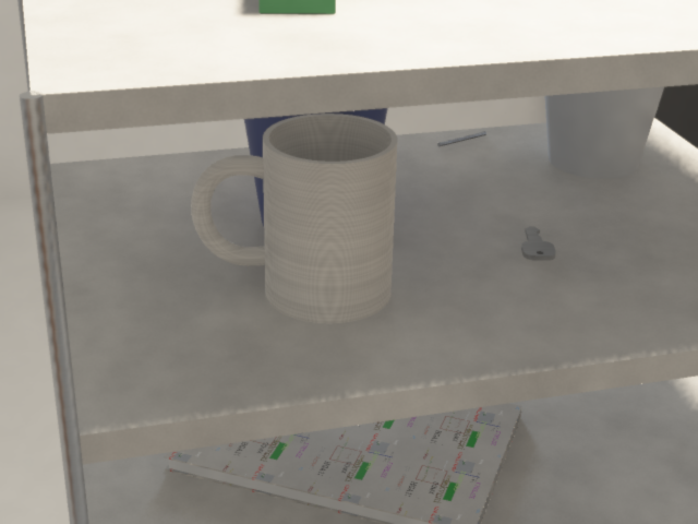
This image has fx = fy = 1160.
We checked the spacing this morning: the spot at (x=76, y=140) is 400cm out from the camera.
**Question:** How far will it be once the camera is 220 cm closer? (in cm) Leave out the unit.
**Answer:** 180

